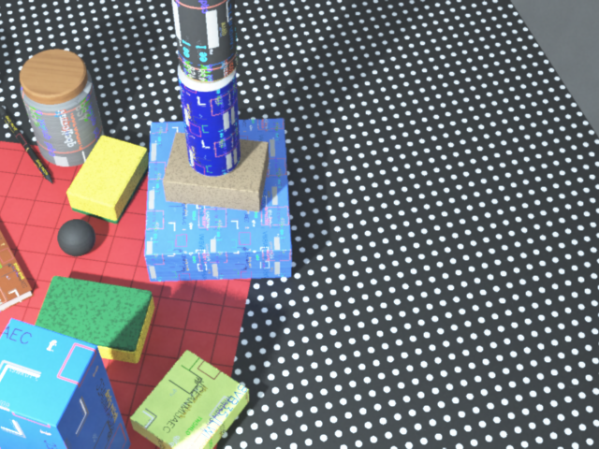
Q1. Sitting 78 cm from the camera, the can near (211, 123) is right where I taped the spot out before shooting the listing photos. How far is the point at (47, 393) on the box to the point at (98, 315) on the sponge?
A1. 20.5 cm

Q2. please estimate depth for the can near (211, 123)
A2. 78 cm

